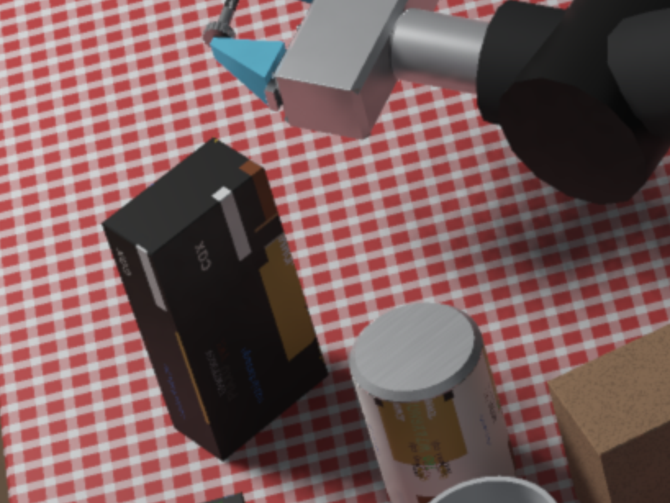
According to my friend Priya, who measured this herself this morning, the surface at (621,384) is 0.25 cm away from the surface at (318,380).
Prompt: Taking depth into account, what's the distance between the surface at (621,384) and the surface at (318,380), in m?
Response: That 0.25 cm doesn't fit this picture. I'd estimate 0.25 m.

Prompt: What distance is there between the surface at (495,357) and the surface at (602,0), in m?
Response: 0.22 m

